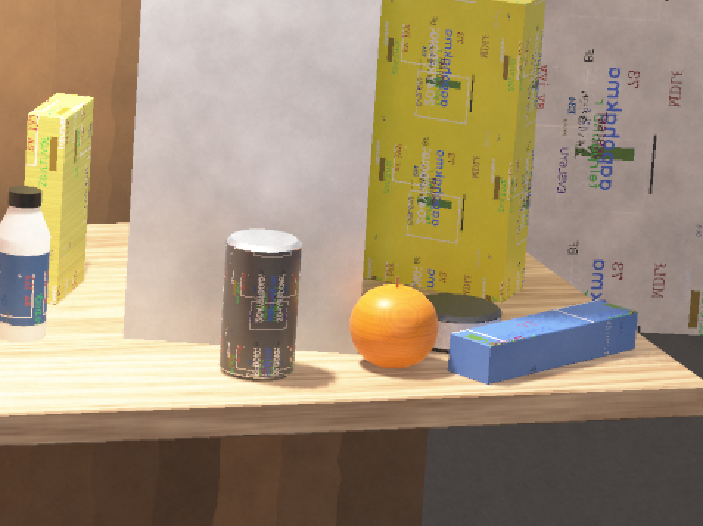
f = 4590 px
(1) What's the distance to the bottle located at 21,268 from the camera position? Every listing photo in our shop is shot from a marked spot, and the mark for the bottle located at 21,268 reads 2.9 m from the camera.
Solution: 2.9 m.
